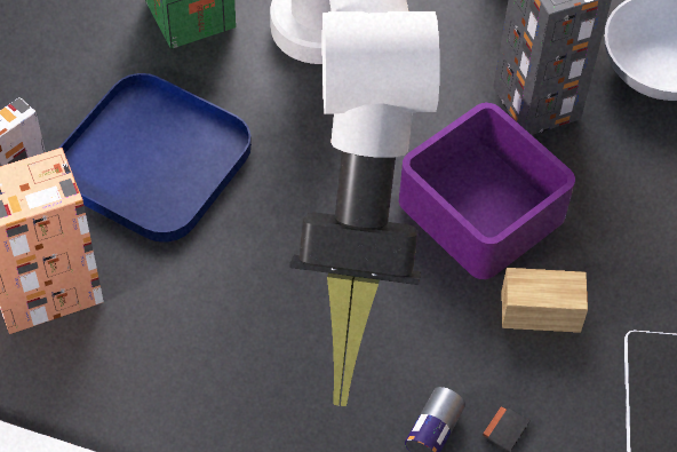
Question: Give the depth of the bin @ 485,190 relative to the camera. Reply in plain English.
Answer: Roughly 60.8 in from the viewpoint.

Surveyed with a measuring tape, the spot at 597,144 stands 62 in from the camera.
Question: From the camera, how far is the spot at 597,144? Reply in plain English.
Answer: 62 in.

